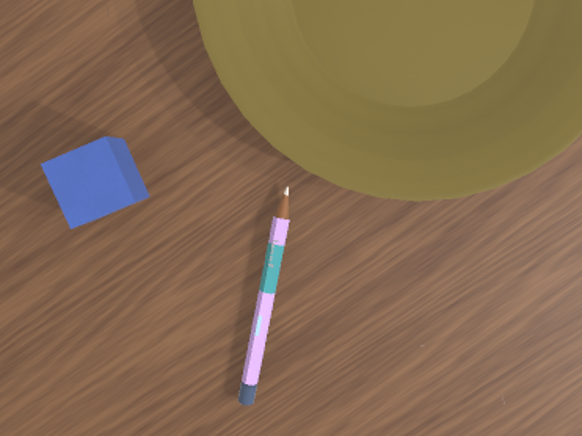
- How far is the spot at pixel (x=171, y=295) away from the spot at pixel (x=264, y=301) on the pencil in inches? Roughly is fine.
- Around 2 inches.
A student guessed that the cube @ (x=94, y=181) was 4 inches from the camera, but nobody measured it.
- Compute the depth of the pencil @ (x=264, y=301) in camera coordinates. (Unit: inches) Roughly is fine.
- Around 10 inches.
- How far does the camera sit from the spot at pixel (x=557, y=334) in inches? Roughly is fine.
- Around 11 inches.
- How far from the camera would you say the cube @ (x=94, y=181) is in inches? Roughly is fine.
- Around 9 inches.
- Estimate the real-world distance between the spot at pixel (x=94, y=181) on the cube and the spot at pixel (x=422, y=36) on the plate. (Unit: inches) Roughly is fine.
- Around 6 inches.
